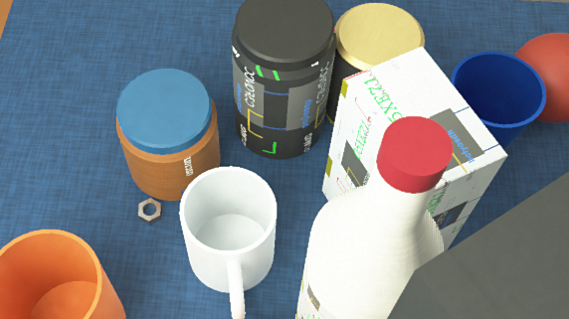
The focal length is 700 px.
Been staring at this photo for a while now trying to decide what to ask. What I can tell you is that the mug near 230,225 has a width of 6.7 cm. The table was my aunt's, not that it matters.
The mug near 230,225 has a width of 6.7 cm.
